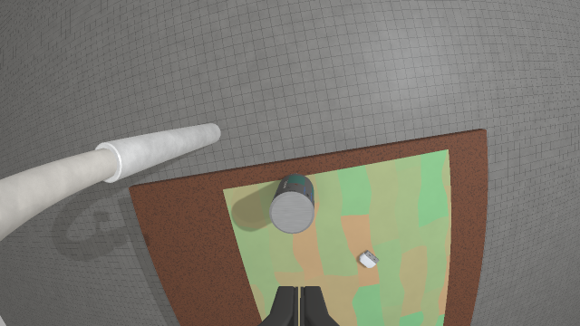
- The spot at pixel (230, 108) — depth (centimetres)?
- Approximately 117.3 centimetres.
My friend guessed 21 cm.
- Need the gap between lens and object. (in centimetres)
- Approximately 117.3 centimetres.
